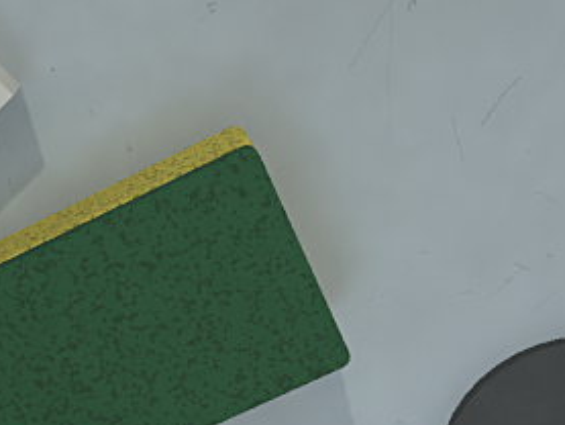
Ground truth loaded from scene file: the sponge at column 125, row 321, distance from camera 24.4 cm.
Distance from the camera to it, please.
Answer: 24.4 cm
